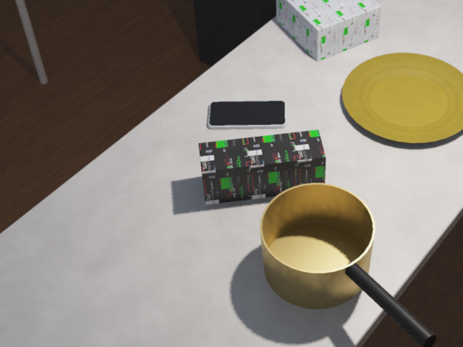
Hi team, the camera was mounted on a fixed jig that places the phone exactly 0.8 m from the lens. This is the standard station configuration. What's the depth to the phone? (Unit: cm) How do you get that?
Distance from the camera ≈ 80.0 cm, as given
So the depth is 80.0 cm.
